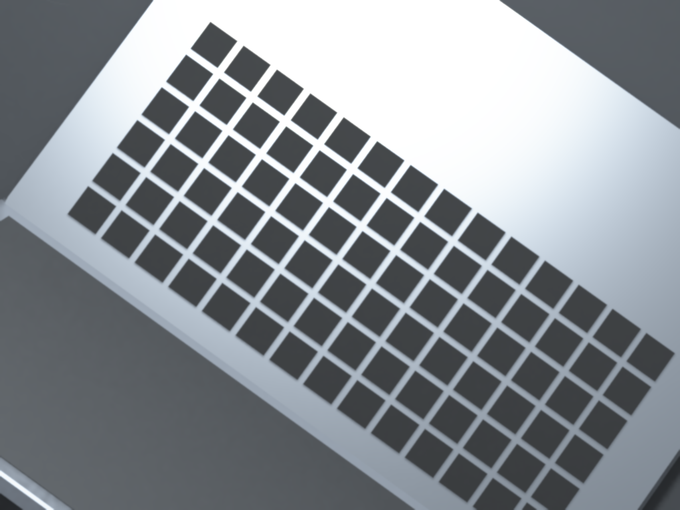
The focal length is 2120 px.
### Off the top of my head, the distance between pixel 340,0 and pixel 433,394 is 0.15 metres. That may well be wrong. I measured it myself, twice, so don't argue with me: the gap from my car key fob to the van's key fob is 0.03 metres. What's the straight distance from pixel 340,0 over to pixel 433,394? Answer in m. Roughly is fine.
Roughly 0.19 metres.

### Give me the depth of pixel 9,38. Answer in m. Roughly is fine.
Roughly 0.99 metres.

